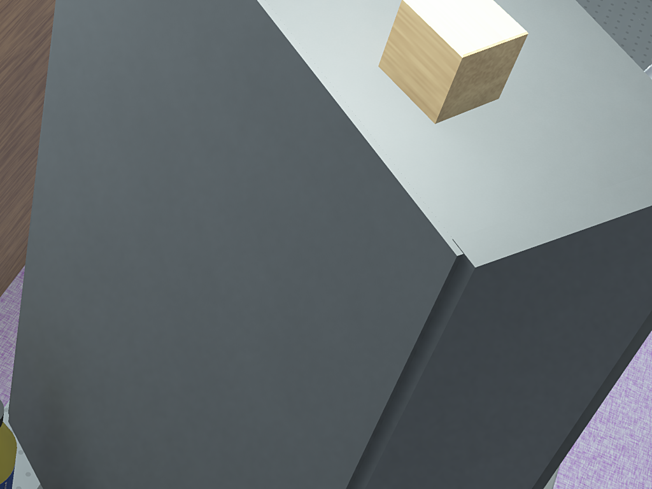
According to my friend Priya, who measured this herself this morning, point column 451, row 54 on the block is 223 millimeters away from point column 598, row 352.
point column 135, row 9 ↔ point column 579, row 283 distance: 305 millimeters
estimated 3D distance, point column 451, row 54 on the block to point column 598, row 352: 223 millimeters
